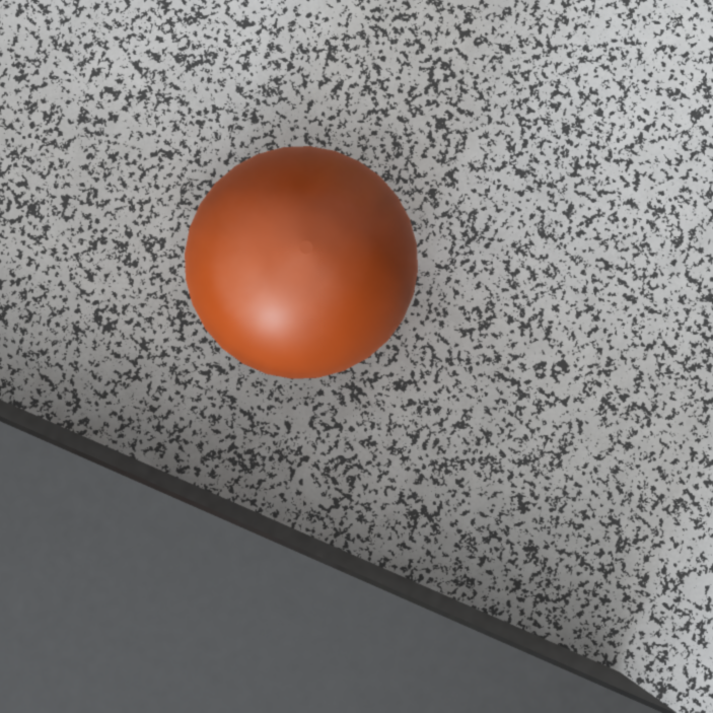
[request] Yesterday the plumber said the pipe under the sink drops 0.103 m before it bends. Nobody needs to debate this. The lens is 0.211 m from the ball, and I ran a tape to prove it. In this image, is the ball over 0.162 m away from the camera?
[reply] Yes
